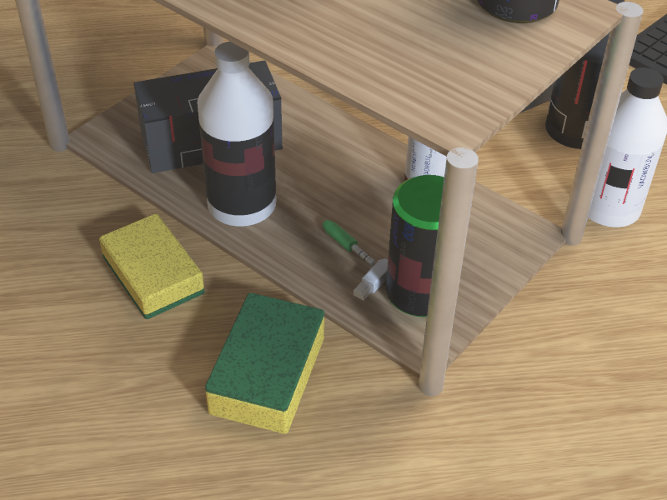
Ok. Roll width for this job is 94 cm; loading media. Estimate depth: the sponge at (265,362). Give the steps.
True span ≈ 11.4 cm
Edges: (241, 422), (287, 302)
Apparent span = sqrt((287 - 241)^2 + (422 - 302)^2) = 129 px
Focal length ≈ 1060 px
Distance = focal length * true span / apparent span = 1060 * 11.4 / 129 = 93.7 cm
